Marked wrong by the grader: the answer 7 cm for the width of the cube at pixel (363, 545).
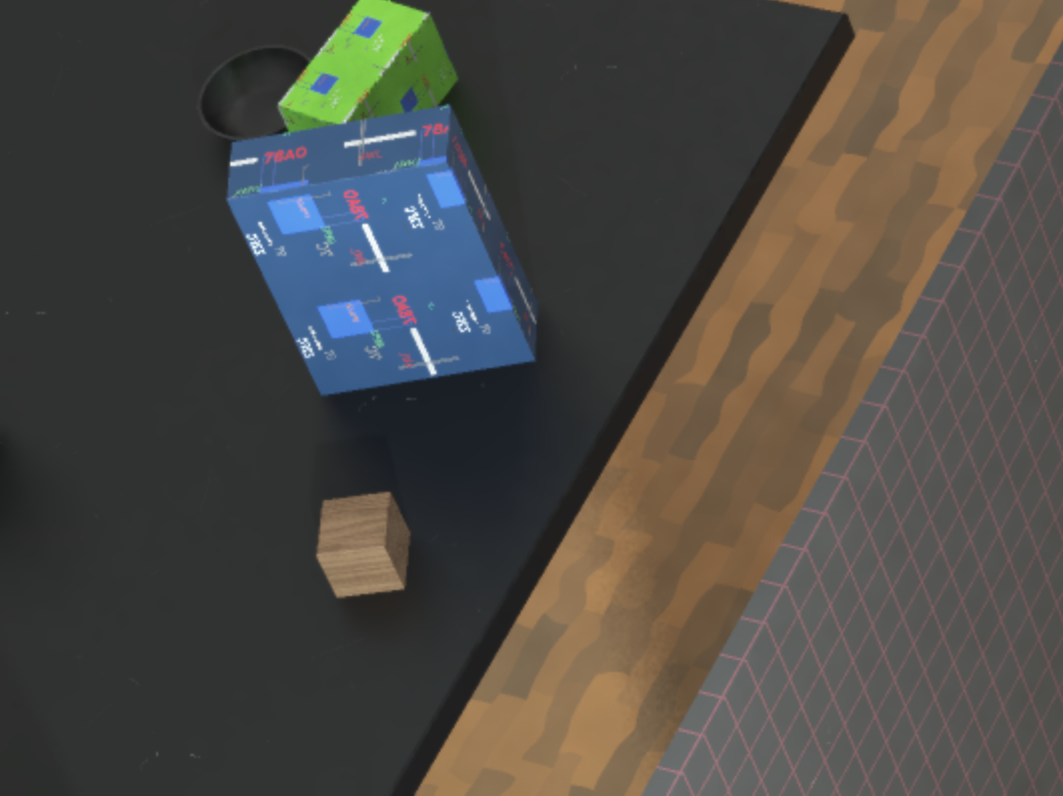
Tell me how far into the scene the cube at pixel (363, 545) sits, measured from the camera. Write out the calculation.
Actual span ≈ 7.0 cm
Edges: (316, 550), (409, 538)
Span in the image = √((409 − 316)² + (550 − 538)²) = 94 px
Focal length ≈ 6540 px
Depth = focal length × actual span ÷ span in the image = 6540 × 7.0 ÷ 94 = 487.0 cm
